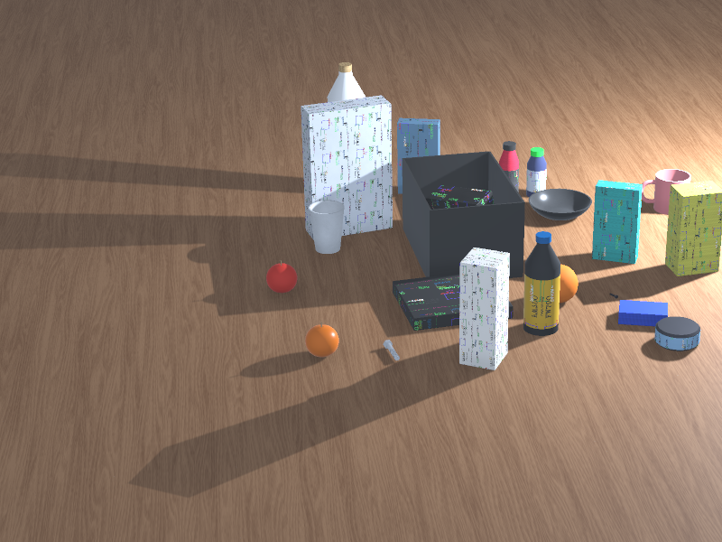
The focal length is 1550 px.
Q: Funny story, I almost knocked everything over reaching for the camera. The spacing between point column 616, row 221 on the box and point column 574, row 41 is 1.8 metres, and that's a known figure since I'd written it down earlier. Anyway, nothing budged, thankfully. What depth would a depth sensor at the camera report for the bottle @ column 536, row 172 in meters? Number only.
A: 4.06
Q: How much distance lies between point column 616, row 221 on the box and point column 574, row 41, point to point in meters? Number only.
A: 1.8
